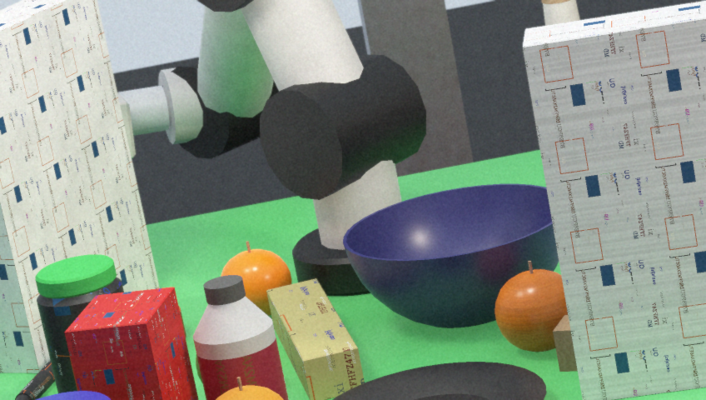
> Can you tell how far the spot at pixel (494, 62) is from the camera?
Around 5.82 m.
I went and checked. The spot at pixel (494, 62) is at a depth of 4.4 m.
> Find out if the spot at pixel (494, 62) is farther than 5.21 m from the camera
No.
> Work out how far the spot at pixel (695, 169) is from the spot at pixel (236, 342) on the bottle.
Around 0.27 m.
